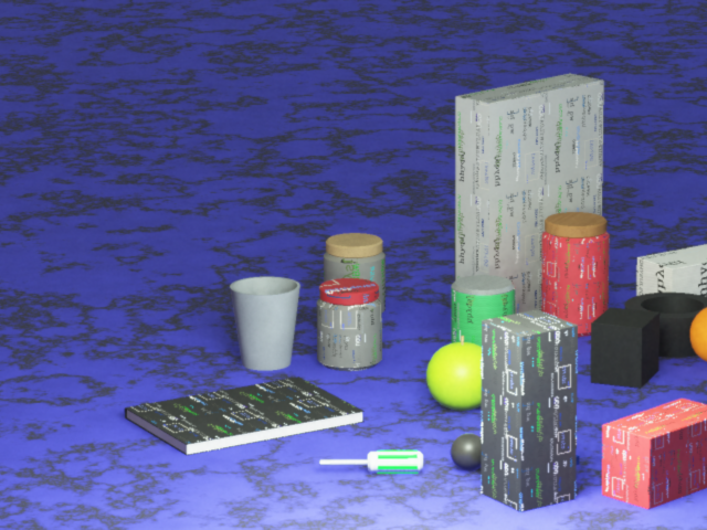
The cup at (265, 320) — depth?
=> Roughly 3.53 m
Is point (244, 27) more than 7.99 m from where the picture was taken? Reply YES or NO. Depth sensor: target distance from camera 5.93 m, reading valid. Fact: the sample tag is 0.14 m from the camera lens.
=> NO
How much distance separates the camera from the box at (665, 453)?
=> Roughly 3.24 m
